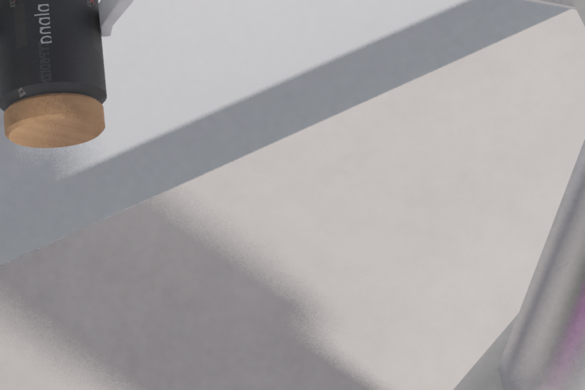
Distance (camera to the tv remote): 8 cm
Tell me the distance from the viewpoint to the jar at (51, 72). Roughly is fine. 102 cm
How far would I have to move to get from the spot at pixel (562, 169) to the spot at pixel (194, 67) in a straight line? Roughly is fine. 27 cm
